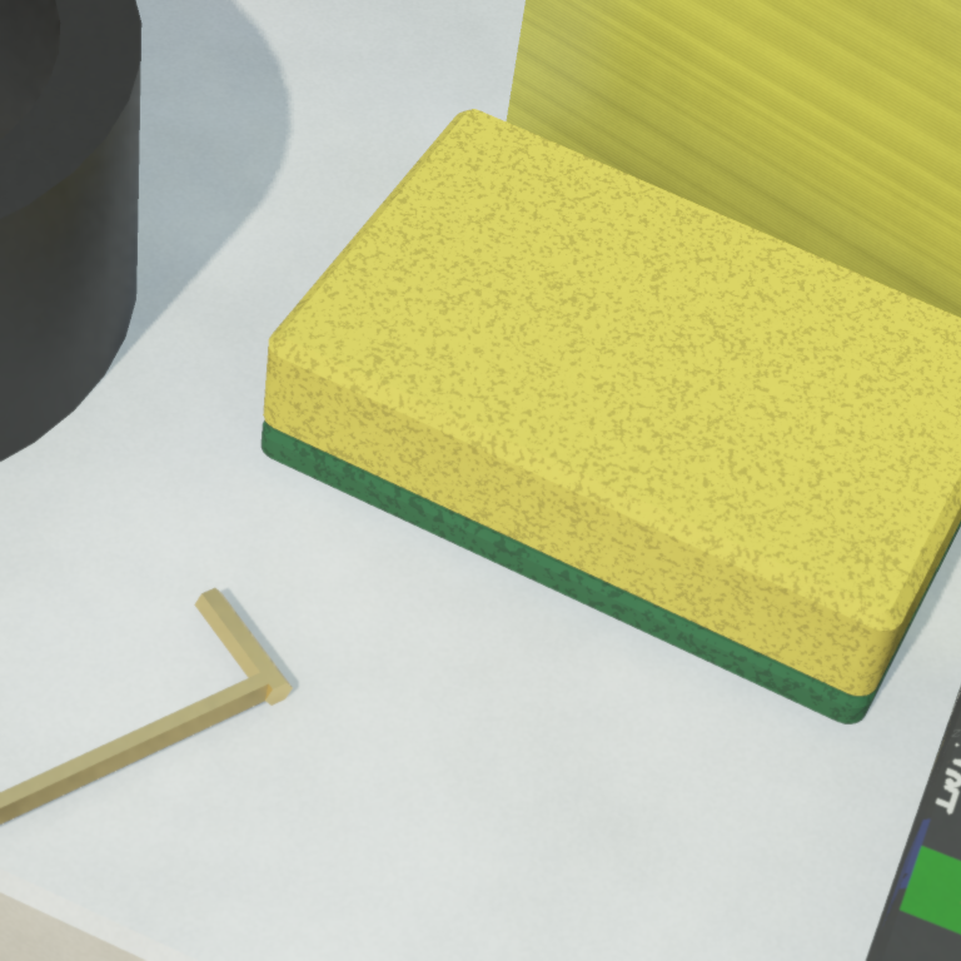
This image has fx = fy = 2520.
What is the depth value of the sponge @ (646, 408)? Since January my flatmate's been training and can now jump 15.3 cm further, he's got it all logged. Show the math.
Real span ≈ 9.9 cm
Endpoints: (337, 258), (951, 543)
Apparent span = √((951 − 337)² + (543 − 258)²) = 677 px
Distance = focal length × real span ÷ apparent span = 2520 × 9.9 ÷ 677 = 36.9 cm
